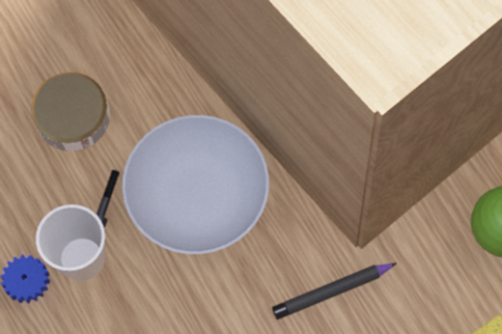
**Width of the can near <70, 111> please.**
0.08m

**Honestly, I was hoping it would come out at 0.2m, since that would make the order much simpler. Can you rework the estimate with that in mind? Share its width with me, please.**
0.08m

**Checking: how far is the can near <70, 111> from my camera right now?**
1.61m

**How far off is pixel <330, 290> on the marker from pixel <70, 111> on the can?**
0.35m

